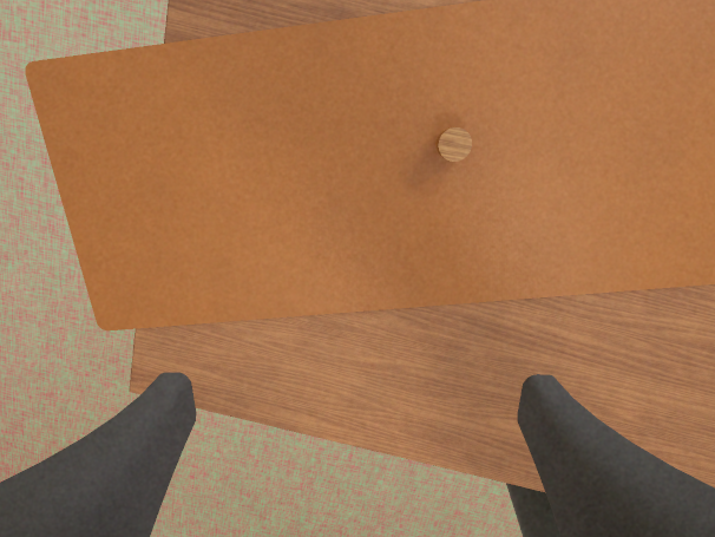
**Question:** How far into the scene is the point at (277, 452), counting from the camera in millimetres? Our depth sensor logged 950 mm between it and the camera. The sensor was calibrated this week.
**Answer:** 950 mm

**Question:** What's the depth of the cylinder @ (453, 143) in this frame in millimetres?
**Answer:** 258 mm

